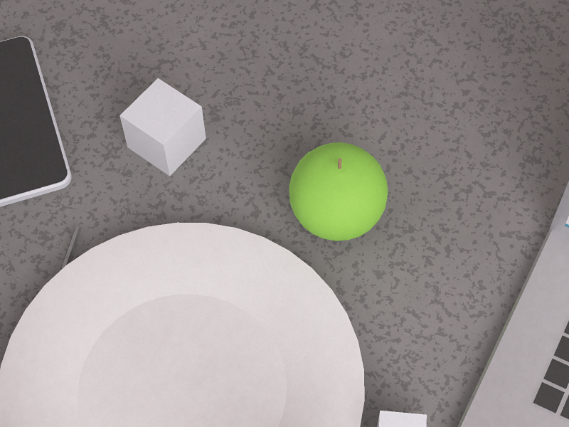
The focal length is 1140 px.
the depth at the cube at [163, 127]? around 831 mm
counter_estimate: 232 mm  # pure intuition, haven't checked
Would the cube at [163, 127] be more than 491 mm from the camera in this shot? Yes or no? yes
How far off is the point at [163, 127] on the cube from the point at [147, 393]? around 194 mm
